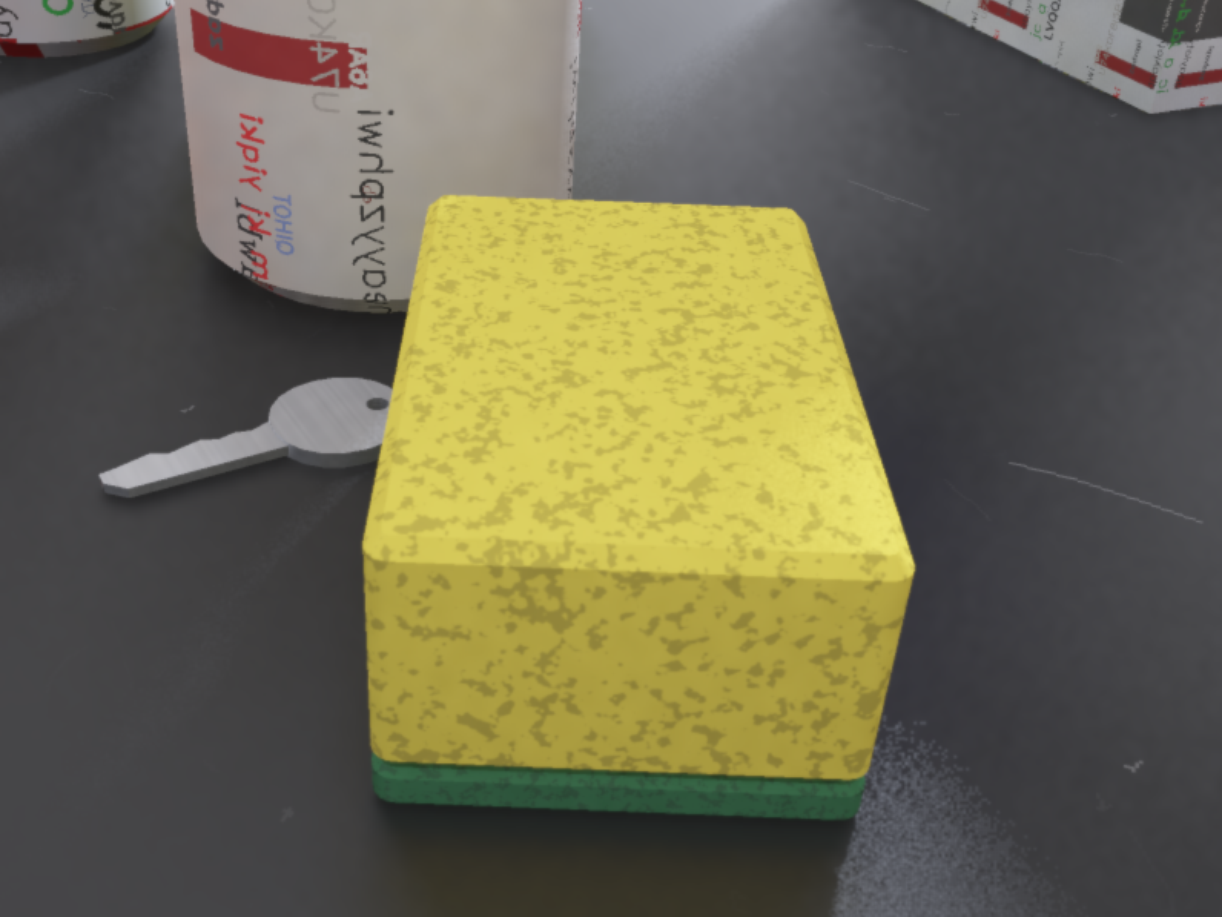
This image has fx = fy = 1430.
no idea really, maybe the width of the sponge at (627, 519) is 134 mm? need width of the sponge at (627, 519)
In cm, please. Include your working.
Distance: about 16.0 cm
Opposite edges: (372, 496), (897, 517)
Size in the image = sqrt((897 - 372)^2 + (517 - 496)^2) = 525 px
Real size = distance * size in the image / focal length = 16.0 * 525 / 1430 = 5.9 cm
